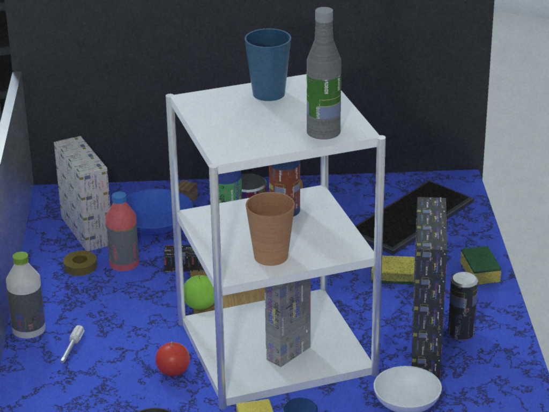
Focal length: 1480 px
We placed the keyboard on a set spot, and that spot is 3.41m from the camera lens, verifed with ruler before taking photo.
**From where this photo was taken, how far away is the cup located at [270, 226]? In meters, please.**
2.71m

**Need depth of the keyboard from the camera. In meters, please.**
3.41m

